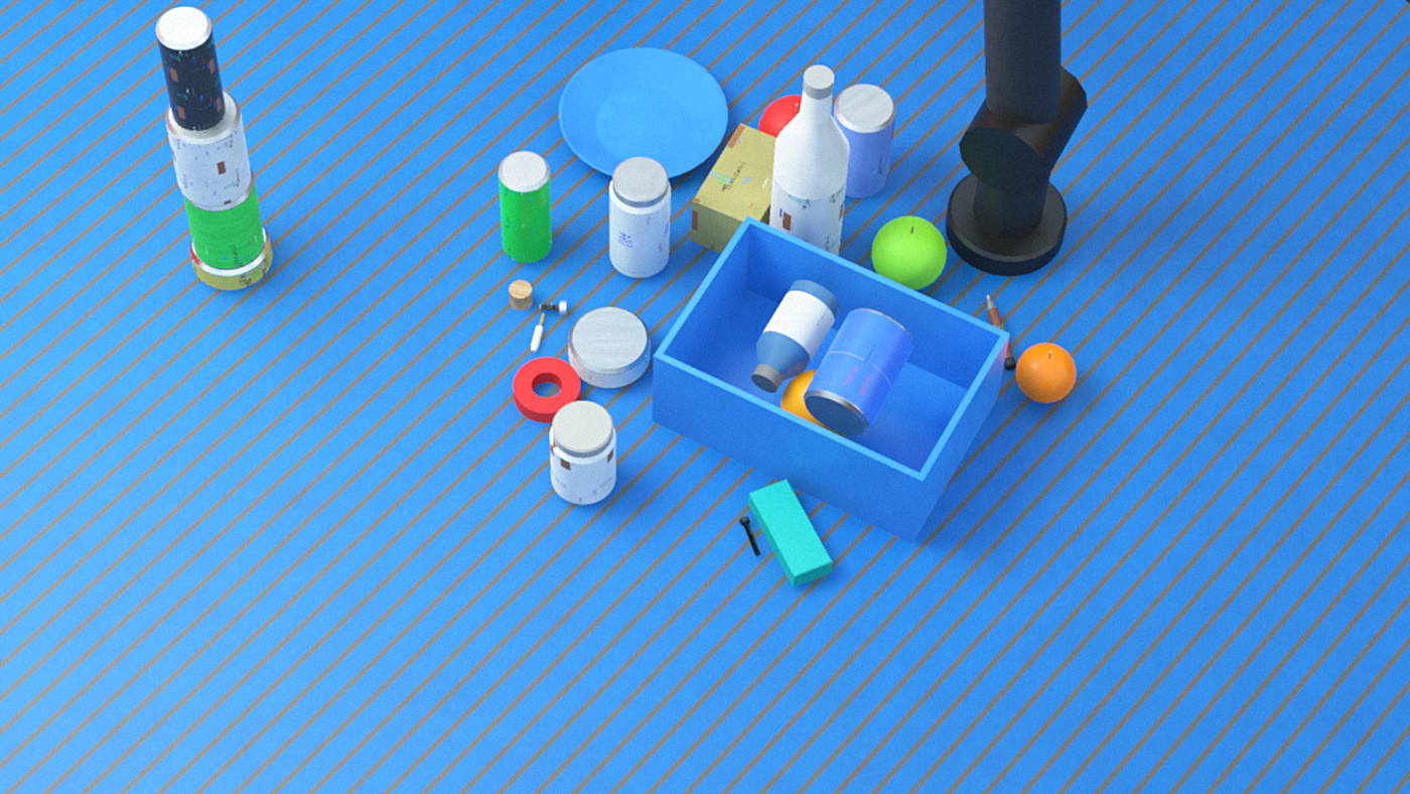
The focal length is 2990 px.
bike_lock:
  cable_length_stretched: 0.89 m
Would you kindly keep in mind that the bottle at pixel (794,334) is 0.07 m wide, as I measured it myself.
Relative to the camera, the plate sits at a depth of 4.2 m.
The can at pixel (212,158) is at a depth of 3.78 m.
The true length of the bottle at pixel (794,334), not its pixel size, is 0.16 m.
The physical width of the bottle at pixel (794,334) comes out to 0.07 m.
